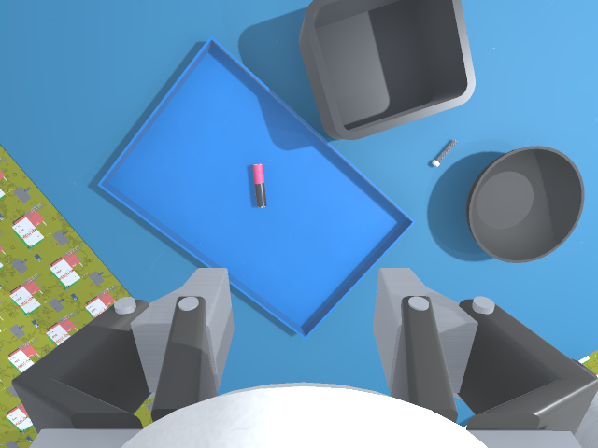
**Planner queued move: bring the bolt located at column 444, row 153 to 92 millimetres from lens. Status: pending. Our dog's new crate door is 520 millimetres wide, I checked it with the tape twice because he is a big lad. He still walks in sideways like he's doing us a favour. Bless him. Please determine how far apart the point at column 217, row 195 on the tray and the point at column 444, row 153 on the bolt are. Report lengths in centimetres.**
24.6

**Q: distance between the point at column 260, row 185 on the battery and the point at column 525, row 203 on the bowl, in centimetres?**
29.8

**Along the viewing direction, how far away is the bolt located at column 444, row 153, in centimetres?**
38.4

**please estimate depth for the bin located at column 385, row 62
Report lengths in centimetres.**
36

